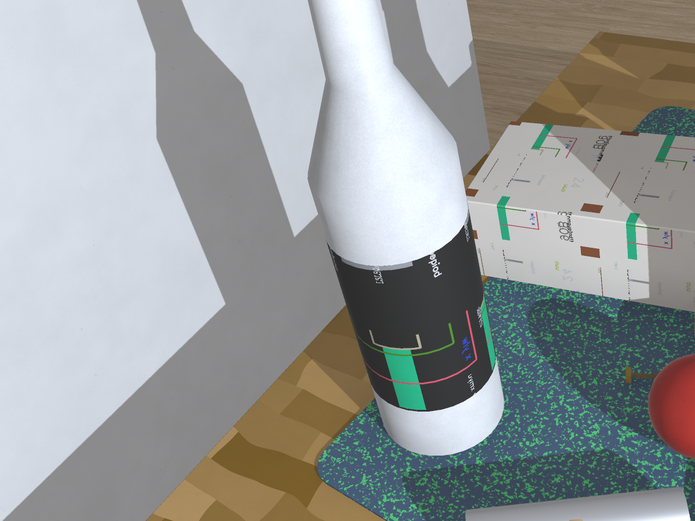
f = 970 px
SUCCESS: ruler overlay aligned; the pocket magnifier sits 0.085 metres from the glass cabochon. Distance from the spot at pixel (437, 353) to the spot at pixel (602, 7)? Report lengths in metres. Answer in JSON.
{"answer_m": 2.472}
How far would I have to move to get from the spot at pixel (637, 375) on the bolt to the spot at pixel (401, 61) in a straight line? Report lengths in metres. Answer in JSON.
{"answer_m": 0.455}
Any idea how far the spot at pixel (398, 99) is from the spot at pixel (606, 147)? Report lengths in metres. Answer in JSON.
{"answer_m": 0.254}
